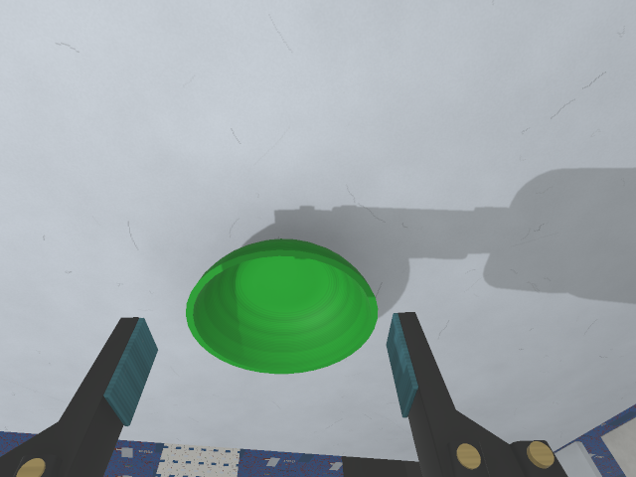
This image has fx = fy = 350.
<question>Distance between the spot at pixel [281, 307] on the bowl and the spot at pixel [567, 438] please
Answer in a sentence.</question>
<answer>Measured in 3D, the distance from the spot at pixel [281, 307] on the bowl to the spot at pixel [567, 438] is 32.6 centimetres.</answer>
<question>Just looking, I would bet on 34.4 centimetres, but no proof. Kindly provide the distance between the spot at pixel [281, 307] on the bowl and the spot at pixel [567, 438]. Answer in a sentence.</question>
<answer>Going straight from the spot at pixel [281, 307] on the bowl to the spot at pixel [567, 438] covers 32.6 centimetres.</answer>
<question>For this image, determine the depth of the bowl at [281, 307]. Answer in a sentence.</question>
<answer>In camera coordinates, the bowl at [281, 307] has a depth of 18.6 centimetres.</answer>
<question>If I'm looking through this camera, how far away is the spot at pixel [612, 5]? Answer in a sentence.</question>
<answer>The camera is separated from the spot at pixel [612, 5] by 11.1 centimetres.</answer>
